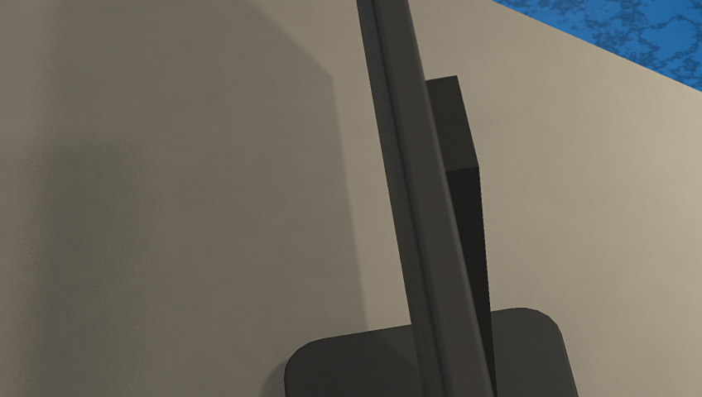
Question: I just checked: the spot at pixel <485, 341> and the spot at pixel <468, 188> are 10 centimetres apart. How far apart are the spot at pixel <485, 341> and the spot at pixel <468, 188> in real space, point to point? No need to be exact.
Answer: 10 centimetres

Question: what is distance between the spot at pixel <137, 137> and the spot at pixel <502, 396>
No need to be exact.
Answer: roughly 35 centimetres

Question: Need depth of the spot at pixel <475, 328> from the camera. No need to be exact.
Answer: roughly 24 centimetres

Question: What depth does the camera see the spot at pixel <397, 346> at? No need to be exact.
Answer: roughly 77 centimetres

